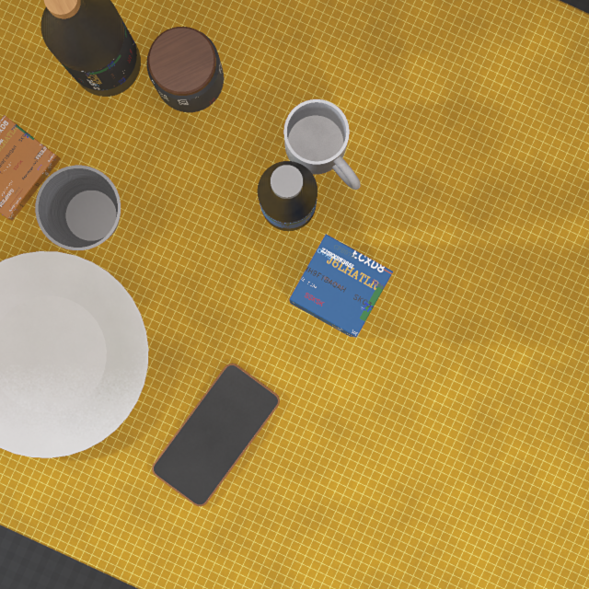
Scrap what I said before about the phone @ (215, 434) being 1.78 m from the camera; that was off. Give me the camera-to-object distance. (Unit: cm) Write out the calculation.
Real size ≈ 7.1 cm
Edges: (189, 415), (242, 454)
Size in pixels = sqrt((242 - 189)^2 + (454 - 415)^2) = 66 px
Focal length ≈ 1450 px
Depth = focal length * real size / size in pixels = 1450 * 7.1 / 66 = 156.0 cm
